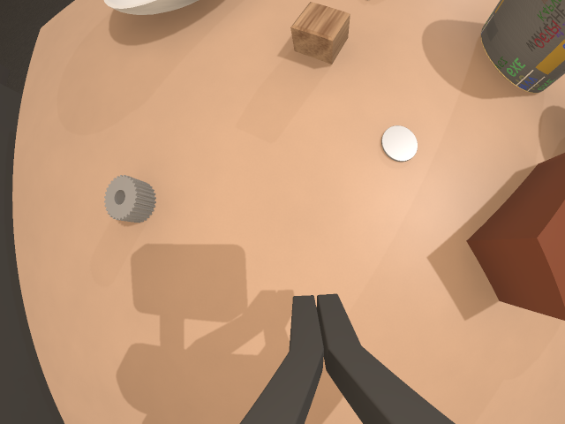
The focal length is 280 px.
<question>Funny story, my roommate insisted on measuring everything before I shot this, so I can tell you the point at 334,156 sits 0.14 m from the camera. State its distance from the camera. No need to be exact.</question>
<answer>It's 0.14 m away.</answer>
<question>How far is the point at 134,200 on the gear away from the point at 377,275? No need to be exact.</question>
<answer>I get 0.13 m.</answer>
